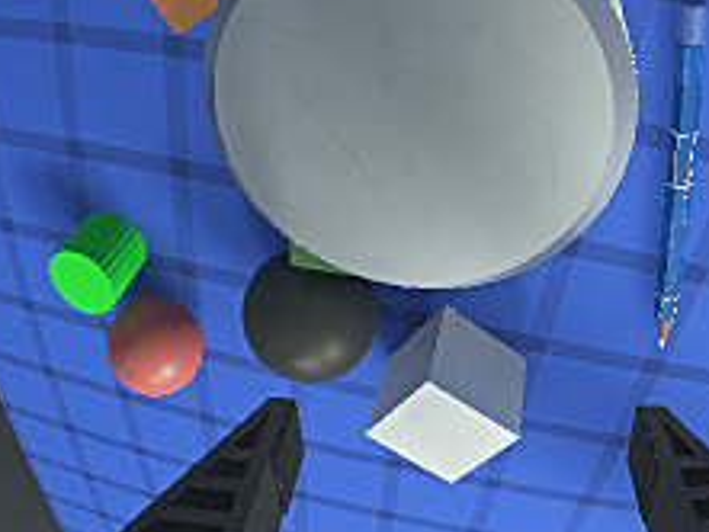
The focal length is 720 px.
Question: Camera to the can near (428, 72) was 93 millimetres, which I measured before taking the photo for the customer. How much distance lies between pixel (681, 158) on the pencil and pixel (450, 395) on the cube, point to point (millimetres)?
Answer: I get 99 millimetres.

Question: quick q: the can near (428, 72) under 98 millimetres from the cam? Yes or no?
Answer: Yes

